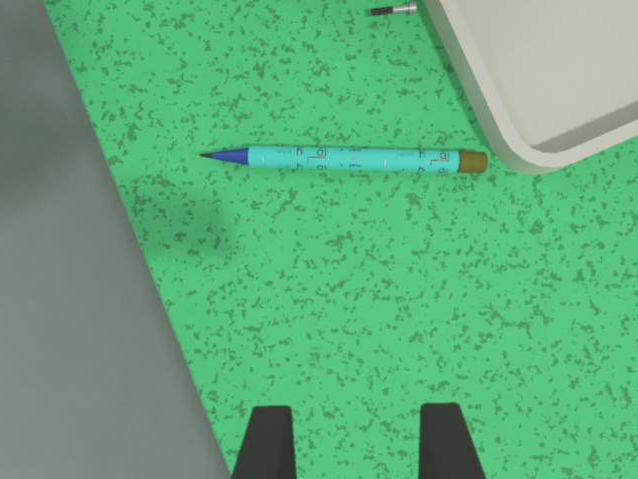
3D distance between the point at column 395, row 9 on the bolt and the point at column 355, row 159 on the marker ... 3 in.
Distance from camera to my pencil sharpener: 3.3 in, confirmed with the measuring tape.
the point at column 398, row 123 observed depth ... 9 in.
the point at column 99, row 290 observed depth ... 24 in.
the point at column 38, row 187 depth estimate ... 22 in.
